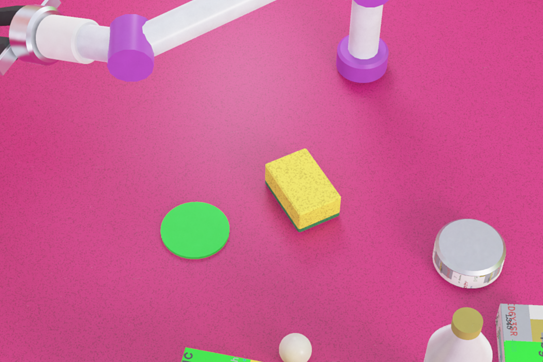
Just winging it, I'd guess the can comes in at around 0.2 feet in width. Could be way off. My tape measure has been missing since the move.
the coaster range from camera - 5 feet.
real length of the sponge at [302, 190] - 0.3 feet.
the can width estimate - 0.3 feet.
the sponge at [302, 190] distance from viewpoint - 5 feet.
